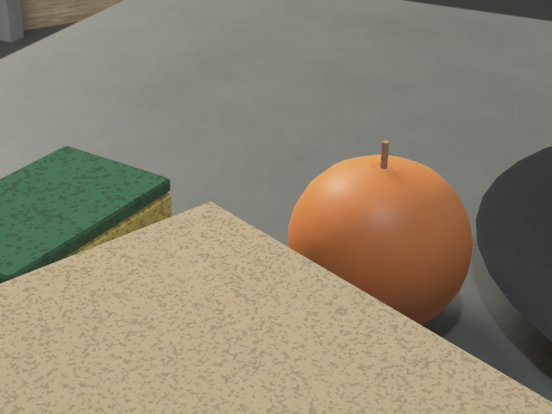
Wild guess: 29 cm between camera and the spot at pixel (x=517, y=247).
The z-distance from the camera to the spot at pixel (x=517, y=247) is 40 cm.
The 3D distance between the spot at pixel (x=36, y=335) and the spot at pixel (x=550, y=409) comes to 15 cm.
